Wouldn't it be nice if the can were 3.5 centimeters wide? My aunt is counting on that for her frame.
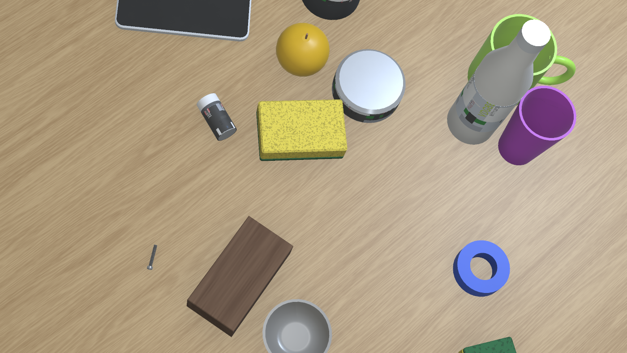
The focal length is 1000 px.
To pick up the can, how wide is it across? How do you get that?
Depth ≈ 118.4 cm
Endpoints: (336, 71), (400, 100)
Span in the image = √((400 - 336)² + (100 - 71)²) = 70 px
Actual span = depth · span in the image / focal length = 118.4 · 70 / 1000 = 8.3 cm
